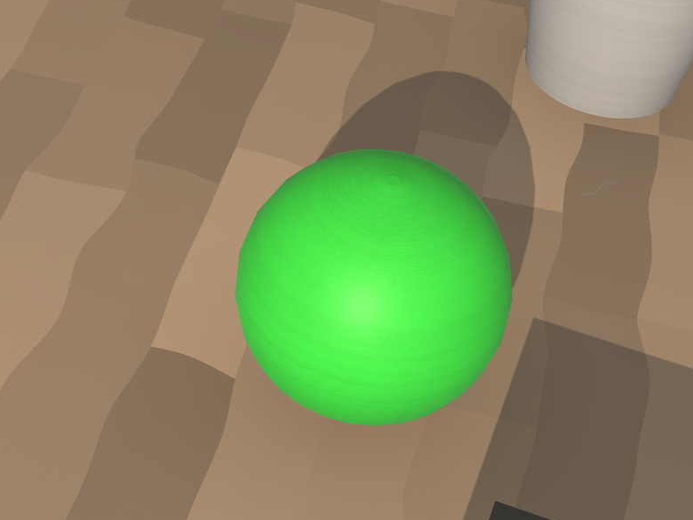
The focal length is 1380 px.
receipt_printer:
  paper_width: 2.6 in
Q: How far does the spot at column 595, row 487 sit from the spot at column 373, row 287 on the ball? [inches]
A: 3.3 in
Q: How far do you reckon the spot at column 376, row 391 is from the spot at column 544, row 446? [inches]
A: 2.3 in
